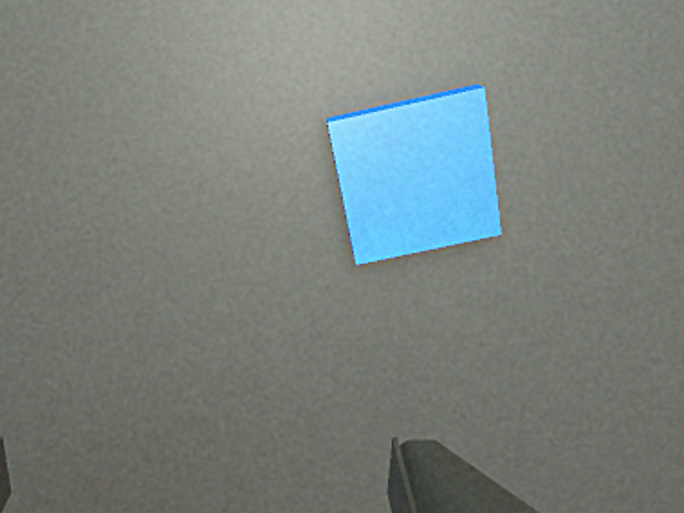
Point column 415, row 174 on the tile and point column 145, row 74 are 11.2 cm apart.
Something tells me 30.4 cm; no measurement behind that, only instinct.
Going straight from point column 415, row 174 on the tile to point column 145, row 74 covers 11.2 cm.
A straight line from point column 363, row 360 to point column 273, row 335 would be 4.3 cm long.
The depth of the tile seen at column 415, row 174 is 28 cm.
